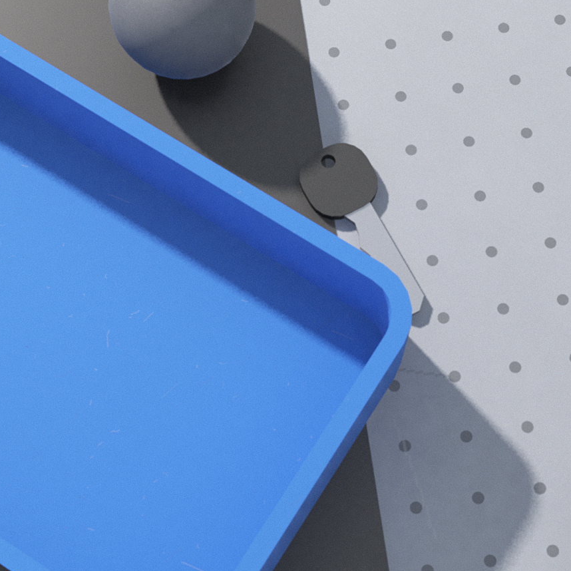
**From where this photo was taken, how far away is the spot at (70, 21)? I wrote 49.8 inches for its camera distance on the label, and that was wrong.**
17.1 inches from the camera.

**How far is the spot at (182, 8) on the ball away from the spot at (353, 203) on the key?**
approx 2.8 inches

